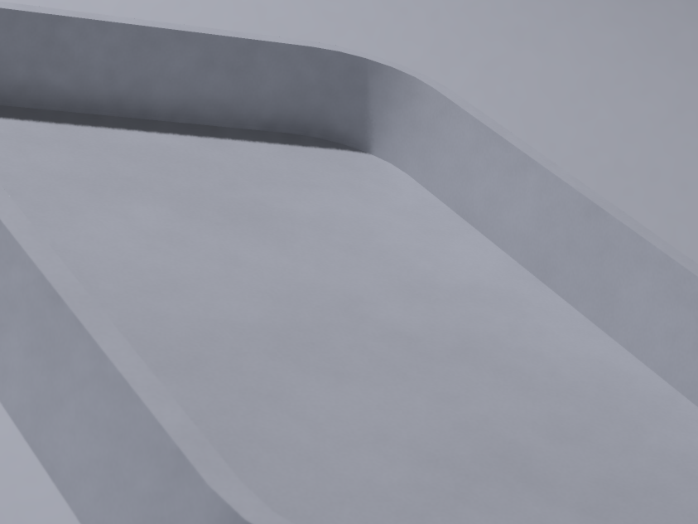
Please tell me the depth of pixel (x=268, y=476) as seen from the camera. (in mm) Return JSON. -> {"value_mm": 387}
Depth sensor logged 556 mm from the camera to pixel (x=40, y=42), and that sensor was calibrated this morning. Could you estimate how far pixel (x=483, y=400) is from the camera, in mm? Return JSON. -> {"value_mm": 452}
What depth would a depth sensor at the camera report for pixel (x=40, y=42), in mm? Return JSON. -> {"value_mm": 556}
